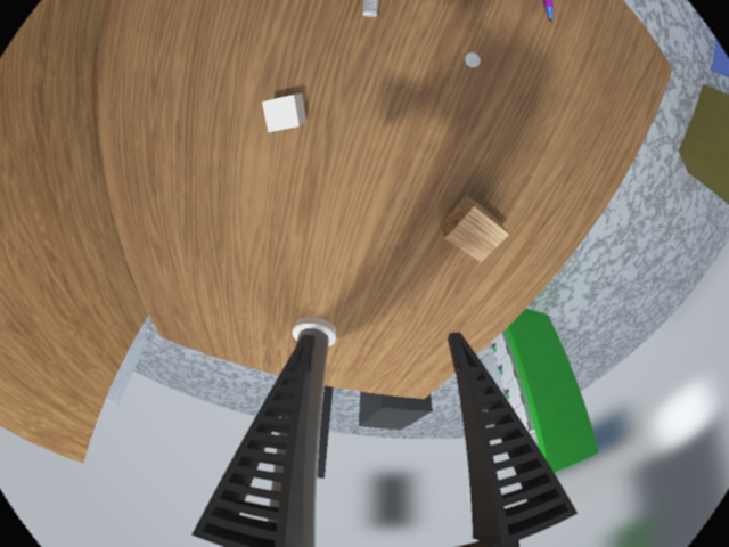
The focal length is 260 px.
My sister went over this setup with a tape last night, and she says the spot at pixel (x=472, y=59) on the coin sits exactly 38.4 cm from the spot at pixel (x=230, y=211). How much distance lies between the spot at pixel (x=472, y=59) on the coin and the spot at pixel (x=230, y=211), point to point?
38.4 cm.
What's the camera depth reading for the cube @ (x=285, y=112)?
About 23.4 cm.
